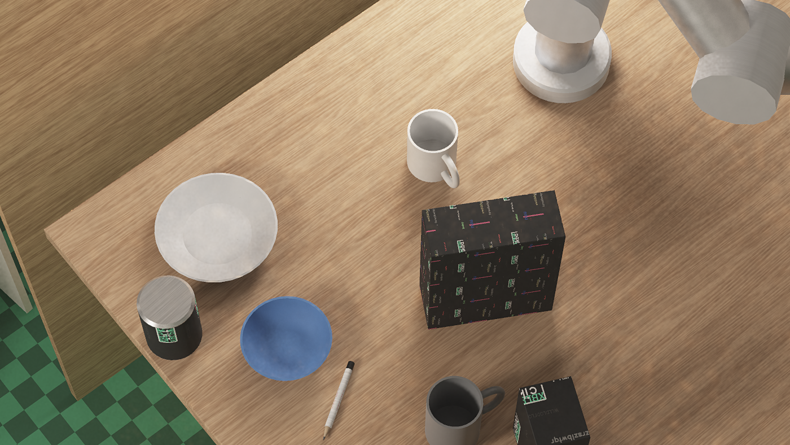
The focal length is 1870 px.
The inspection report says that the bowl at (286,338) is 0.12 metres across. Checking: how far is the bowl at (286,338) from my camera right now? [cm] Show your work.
Actual size ≈ 12.0 cm (your figure)
Edge pixels: (240, 342), (331, 335)
Size in pixels = √((331 - 240)² + (342 - 335)²) = 91 px
Depth = focal length · actual size / size in pixels = 1870 · 12.0 / 91 = 246.6 cm
